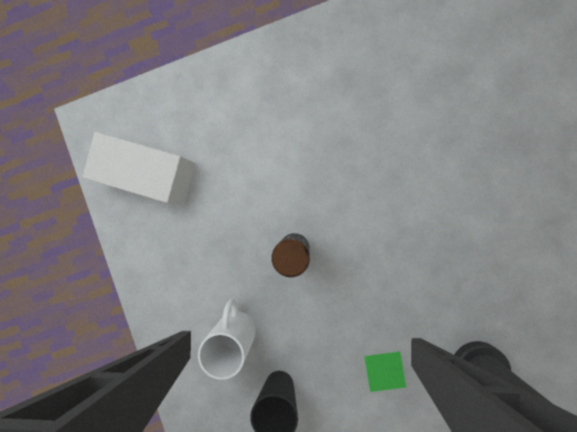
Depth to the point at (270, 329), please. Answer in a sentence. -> I'd estimate 555 mm.
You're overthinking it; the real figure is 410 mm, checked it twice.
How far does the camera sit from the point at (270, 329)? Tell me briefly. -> According to the information above, 410 mm.
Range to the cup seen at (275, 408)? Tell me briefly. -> 390 mm from the camera.
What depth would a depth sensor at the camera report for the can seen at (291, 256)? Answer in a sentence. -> That's 308 mm.
